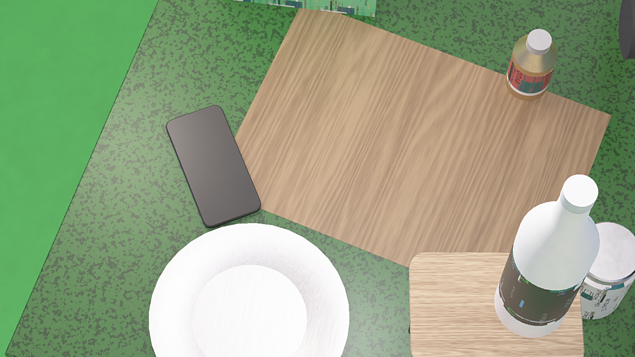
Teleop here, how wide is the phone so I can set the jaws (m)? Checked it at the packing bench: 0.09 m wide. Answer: 0.09
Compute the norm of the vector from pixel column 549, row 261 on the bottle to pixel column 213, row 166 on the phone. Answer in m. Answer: 0.73
